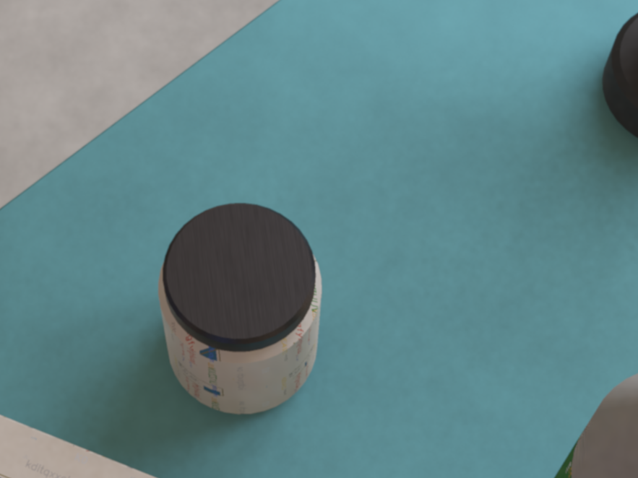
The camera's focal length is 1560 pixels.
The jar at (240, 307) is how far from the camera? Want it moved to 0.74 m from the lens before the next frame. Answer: The depth is 0.746 m.
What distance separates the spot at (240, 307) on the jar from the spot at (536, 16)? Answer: Somewhere around 0.309 m.
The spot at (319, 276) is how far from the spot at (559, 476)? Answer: Approximately 0.155 m.
